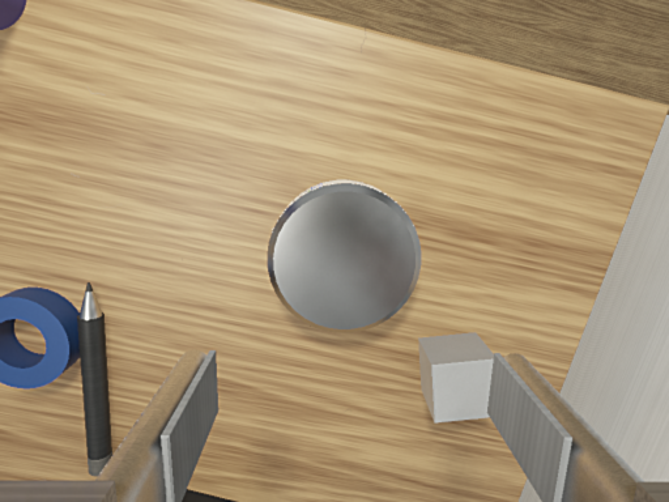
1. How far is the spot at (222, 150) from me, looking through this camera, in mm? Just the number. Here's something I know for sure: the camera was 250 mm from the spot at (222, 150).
250
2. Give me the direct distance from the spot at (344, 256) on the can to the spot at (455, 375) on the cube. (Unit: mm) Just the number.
95
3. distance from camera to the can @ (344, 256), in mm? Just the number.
229
